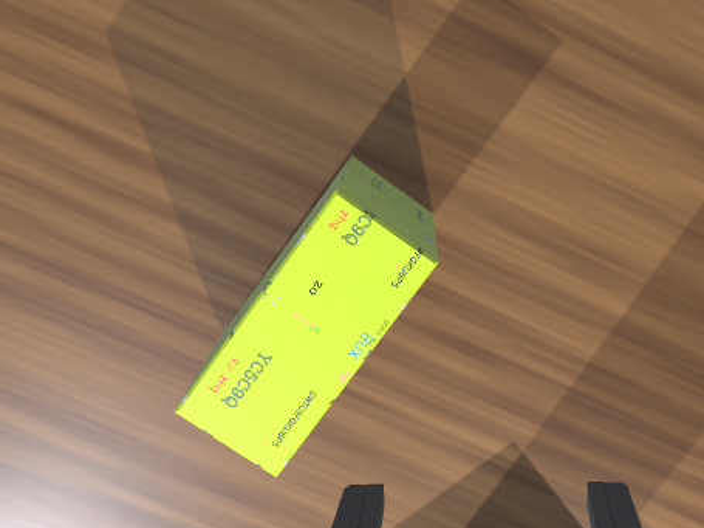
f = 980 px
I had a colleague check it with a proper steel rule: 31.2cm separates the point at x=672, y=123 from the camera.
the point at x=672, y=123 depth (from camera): 31.2cm
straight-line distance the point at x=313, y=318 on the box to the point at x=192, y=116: 9.4cm
